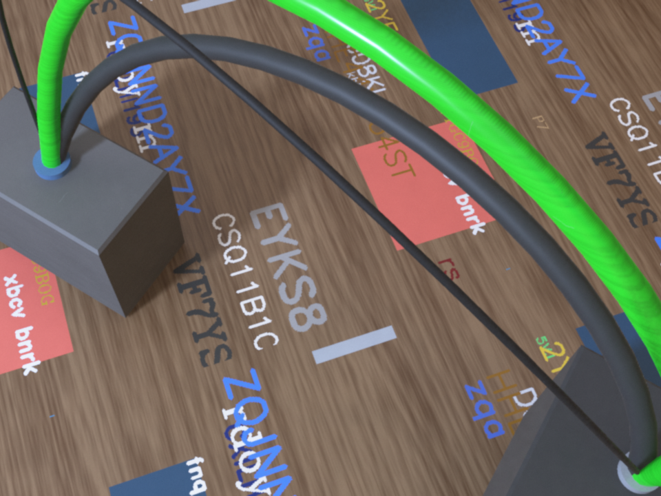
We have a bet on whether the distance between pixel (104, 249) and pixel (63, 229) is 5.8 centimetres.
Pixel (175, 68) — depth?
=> 70.2 centimetres.
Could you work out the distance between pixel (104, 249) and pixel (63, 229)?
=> 2.9 centimetres.
